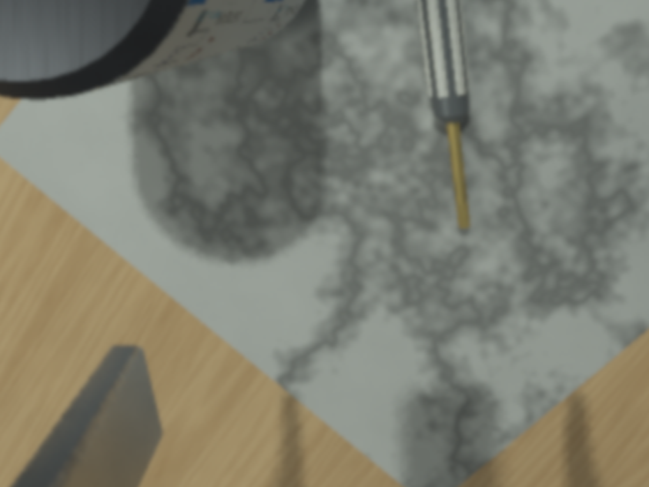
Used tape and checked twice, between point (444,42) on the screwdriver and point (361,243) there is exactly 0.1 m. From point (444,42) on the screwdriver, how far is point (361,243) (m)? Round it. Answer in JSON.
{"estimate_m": 0.1}
